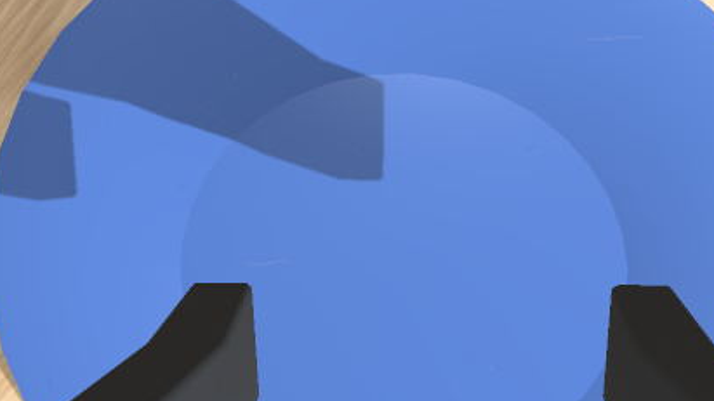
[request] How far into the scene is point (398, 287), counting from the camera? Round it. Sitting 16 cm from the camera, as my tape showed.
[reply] That's 16 cm.
